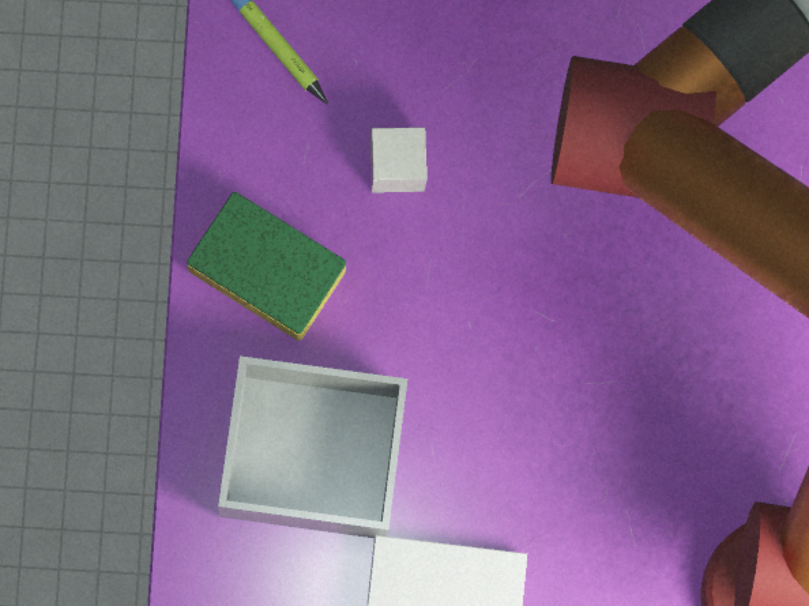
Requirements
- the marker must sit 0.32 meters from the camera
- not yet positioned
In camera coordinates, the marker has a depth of 2.2 meters.
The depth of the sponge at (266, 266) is 2.14 meters.
